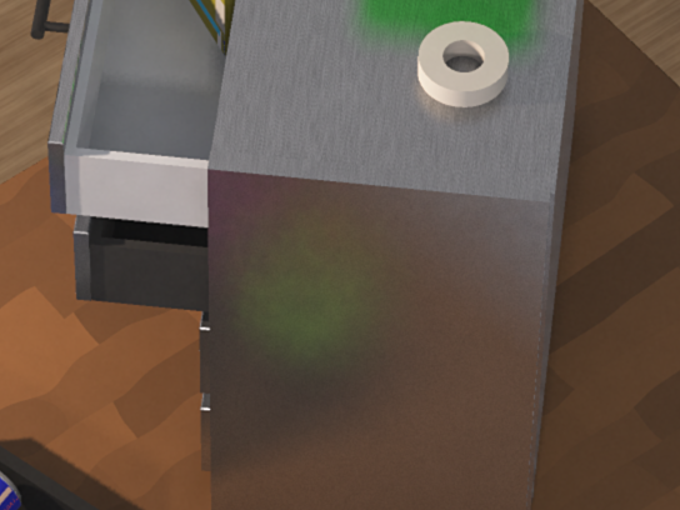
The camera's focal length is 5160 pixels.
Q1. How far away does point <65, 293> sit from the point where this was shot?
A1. 4.38 meters.

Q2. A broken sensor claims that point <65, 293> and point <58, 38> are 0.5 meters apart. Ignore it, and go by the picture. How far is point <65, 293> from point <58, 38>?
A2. 1.08 meters.

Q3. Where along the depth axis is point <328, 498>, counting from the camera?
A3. 4.21 meters.

